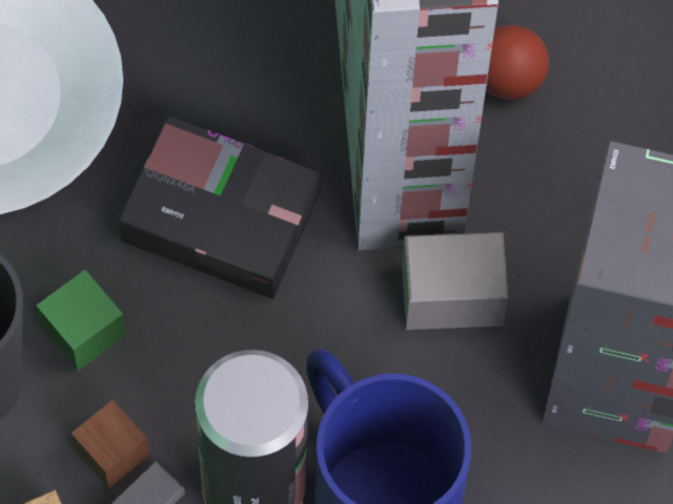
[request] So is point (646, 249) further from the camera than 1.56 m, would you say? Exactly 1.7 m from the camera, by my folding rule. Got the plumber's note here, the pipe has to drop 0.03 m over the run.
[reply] Yes
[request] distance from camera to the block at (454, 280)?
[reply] 1.9 m
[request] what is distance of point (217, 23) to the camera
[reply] 2.03 m
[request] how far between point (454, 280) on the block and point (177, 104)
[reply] 0.24 m
